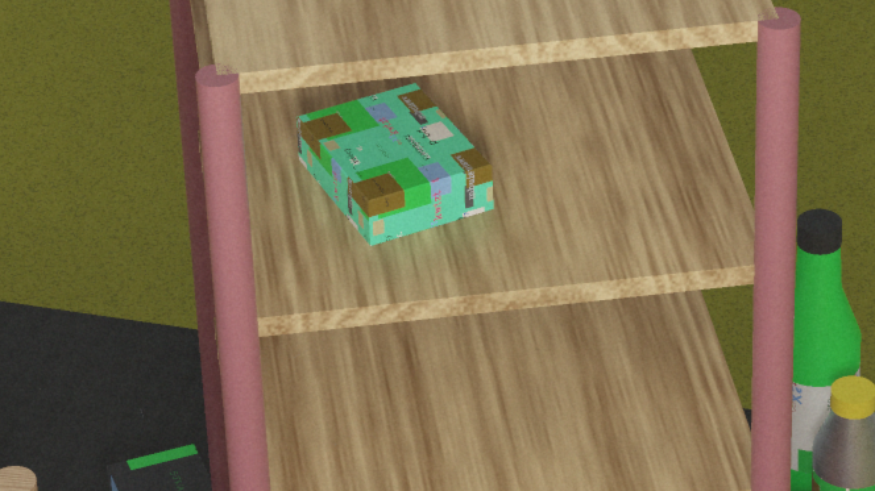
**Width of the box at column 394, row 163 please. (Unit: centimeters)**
Around 8 cm.

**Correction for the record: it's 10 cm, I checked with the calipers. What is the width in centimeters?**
10 cm.

